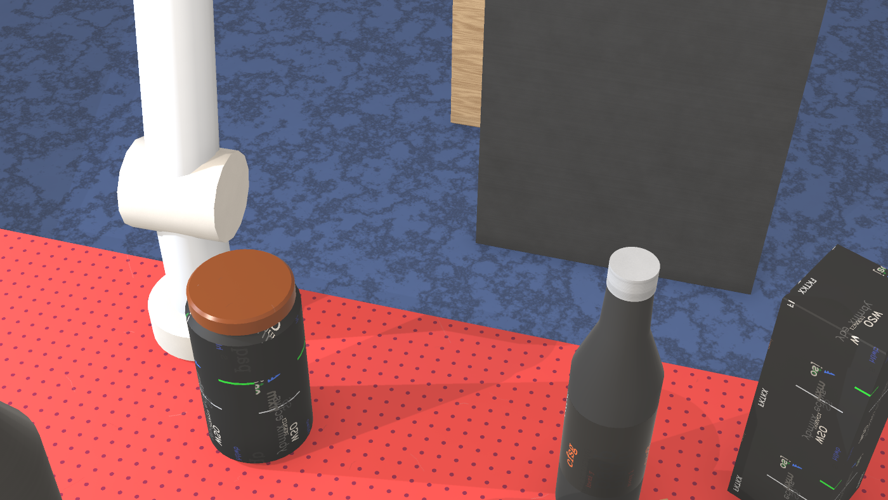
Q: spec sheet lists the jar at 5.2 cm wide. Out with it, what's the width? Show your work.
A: Real size = 5.2 cm (your figure)
There's nothing to calculate: the width is 5.2 cm.
